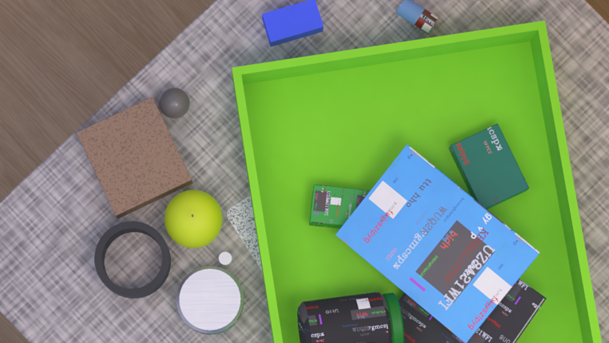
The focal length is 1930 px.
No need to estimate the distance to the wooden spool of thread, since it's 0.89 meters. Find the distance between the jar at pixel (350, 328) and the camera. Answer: 2.33 meters
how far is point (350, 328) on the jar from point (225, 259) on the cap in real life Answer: 0.2 meters
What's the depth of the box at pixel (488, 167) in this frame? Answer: 2.45 meters
